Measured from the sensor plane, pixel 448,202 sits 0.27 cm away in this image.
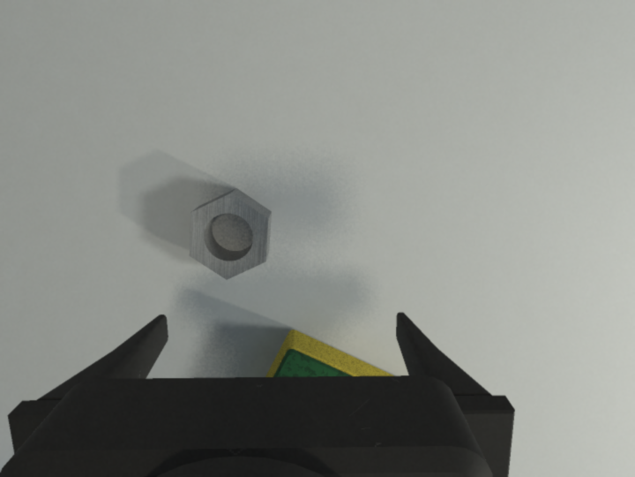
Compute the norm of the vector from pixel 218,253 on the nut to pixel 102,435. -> 0.191 m
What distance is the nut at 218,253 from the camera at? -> 0.264 m
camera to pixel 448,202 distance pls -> About 0.272 m, going by the photo. Is 0.27 cm a typo?
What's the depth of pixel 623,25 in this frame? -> 0.253 m
